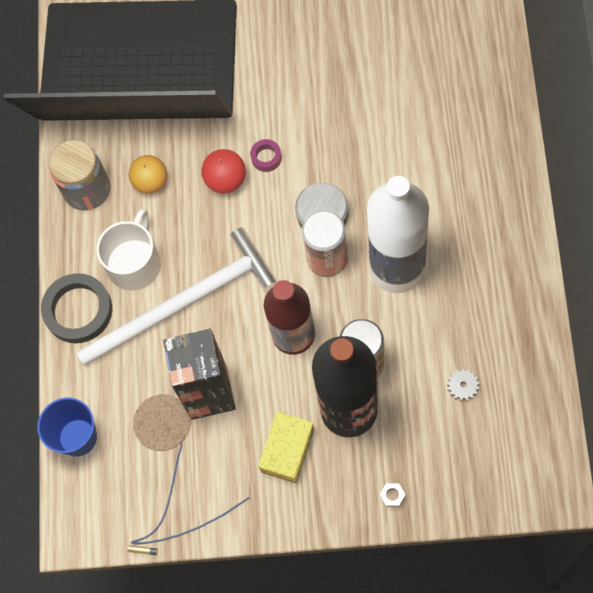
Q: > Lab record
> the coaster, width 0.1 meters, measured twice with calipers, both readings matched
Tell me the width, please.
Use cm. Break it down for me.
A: Actual size = 10.0 cm (your figure)
So the width is 10.0 cm.
